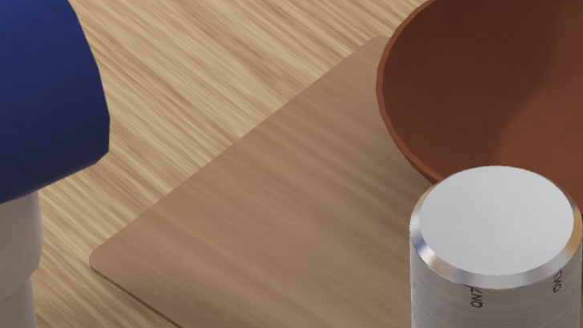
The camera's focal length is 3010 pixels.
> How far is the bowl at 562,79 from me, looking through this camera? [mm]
1495 millimetres
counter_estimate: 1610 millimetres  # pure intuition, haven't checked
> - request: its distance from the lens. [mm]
1495 millimetres
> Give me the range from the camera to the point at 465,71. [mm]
1487 millimetres
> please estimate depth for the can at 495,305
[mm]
1263 millimetres
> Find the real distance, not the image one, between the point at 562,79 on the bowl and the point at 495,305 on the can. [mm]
258 millimetres
